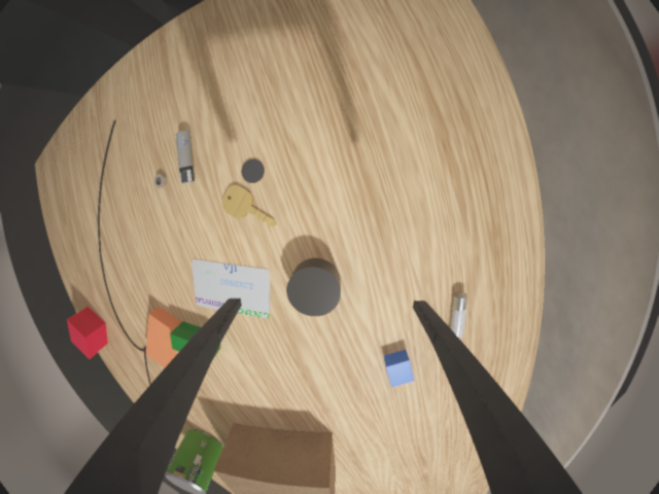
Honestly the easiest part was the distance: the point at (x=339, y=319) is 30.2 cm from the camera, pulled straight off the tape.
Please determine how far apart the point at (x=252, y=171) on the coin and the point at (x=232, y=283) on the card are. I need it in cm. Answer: approximately 13.9 cm
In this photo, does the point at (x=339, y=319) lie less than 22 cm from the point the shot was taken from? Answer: no
